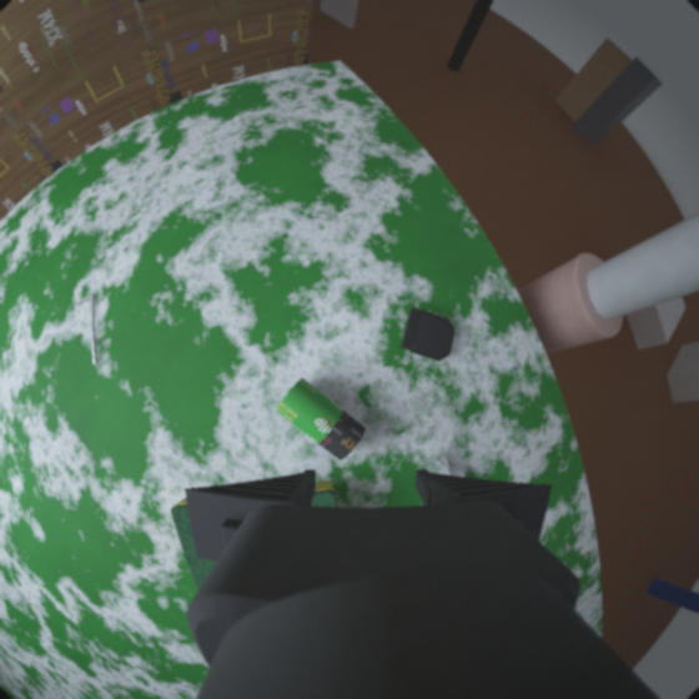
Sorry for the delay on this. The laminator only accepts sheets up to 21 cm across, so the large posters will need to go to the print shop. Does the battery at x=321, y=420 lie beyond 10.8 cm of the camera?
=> yes
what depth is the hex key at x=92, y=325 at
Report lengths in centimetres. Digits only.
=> 17.6
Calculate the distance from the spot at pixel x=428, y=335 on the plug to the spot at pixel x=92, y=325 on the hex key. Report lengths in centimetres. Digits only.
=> 25.7
